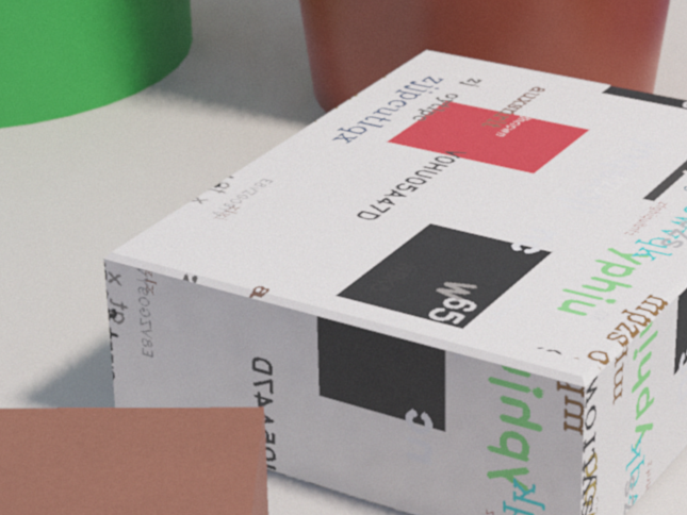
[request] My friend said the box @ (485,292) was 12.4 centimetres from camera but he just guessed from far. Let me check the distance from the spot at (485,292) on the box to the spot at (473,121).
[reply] 5.6 centimetres.
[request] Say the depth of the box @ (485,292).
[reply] 27.6 centimetres.
